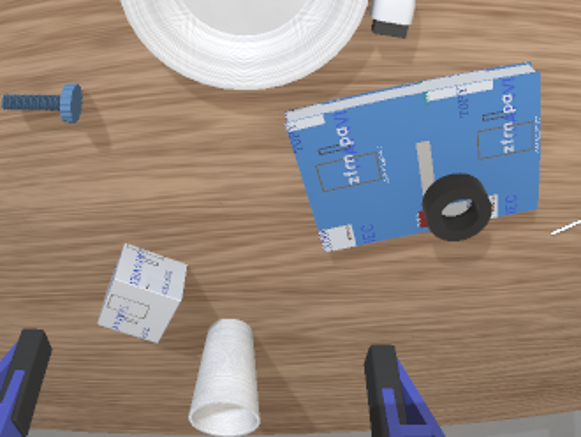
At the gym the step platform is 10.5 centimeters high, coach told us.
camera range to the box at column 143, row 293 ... 43.9 centimeters
